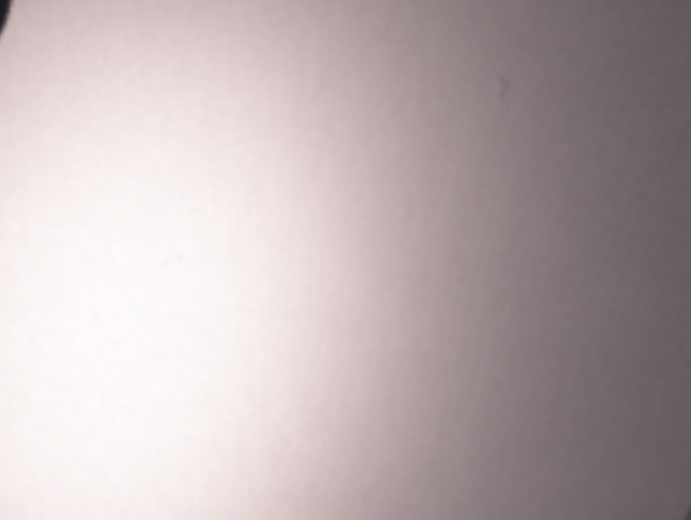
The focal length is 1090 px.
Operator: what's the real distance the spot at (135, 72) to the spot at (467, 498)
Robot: 13.4 cm.
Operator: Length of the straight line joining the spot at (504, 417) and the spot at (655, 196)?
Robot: 6.7 cm.
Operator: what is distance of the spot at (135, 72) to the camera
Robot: 19.6 cm.
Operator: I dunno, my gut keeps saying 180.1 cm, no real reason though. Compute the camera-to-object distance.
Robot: 19.6 cm.
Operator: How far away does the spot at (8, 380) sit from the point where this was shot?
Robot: 24.8 cm.
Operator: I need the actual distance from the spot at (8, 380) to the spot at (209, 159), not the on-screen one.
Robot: 8 cm.
